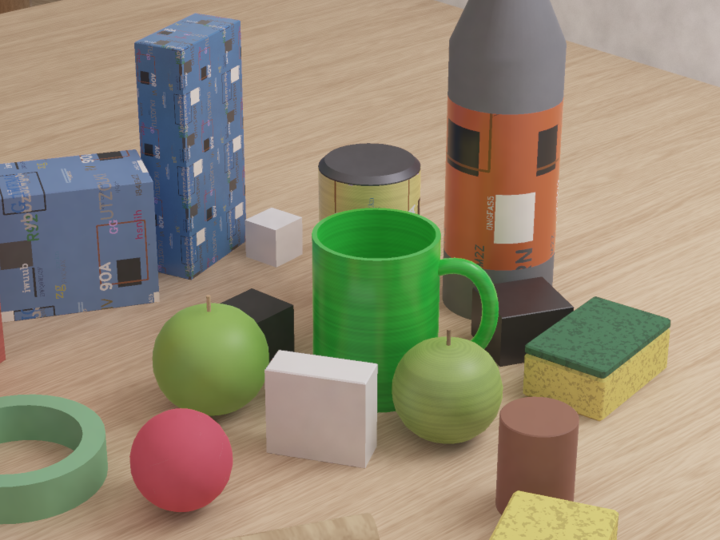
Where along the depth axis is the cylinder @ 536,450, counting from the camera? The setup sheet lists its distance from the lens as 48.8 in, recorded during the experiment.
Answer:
The z-distance from the camera to the cylinder @ 536,450 is 48.8 in.
